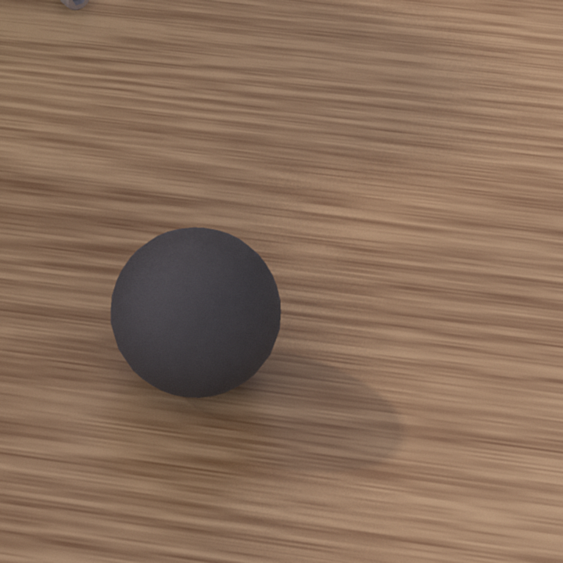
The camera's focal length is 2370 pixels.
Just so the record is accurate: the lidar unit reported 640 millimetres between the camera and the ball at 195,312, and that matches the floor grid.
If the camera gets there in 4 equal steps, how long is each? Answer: It works out to 160 millimetres.
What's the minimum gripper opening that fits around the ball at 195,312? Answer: 47 millimetres
